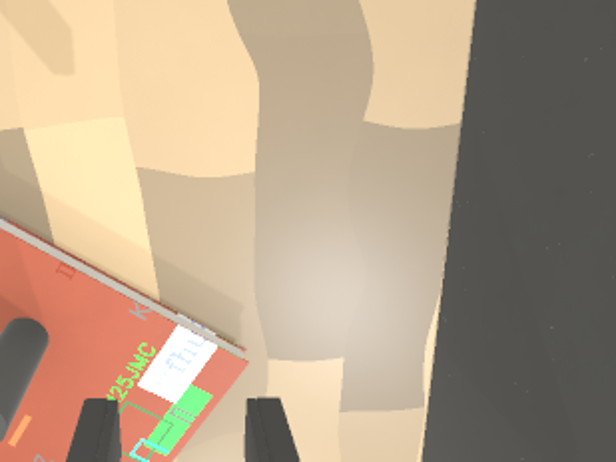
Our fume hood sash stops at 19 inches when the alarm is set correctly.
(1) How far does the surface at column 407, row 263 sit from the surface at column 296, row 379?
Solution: About 3.8 inches
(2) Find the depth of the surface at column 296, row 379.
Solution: About 12.4 inches
